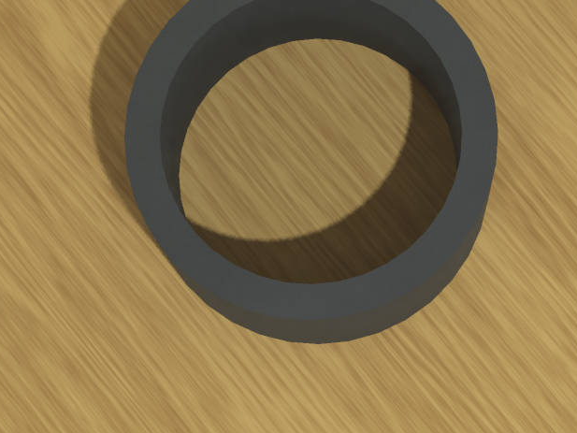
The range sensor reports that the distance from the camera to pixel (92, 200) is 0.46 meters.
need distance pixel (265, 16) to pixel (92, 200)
0.057 meters.

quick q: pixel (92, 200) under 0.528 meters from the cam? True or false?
True.

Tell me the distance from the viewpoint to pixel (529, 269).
0.452 meters.

